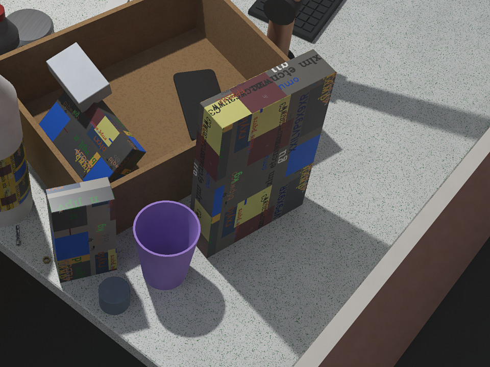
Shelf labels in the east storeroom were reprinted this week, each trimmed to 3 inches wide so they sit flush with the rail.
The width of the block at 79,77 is 2 inches.
